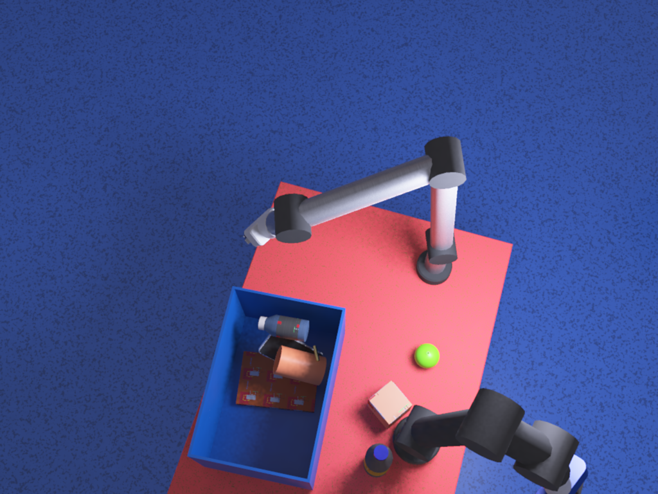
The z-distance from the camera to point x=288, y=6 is 10.5 feet.
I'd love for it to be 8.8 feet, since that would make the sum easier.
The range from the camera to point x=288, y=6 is 10.5 feet.
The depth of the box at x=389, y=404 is 5.8 feet.
